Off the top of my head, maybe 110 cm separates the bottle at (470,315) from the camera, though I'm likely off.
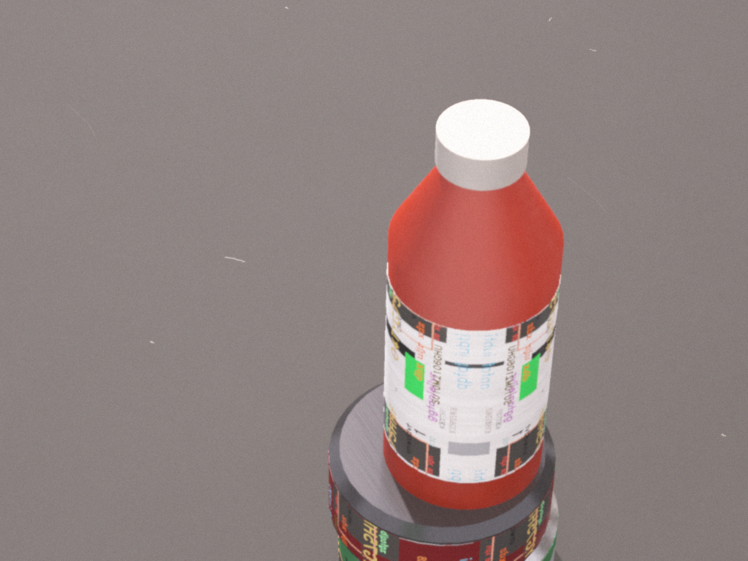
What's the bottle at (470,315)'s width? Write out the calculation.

Depth ≈ 70.2 cm
Opposite edges: (386, 301), (556, 307)
Size in the image = √((556 − 386)² + (307 − 301)²) = 170 px
Focal length ≈ 2070 px
Physical size = depth × size in the image / focal length = 70.2 × 170 / 2070 = 5.8 cm
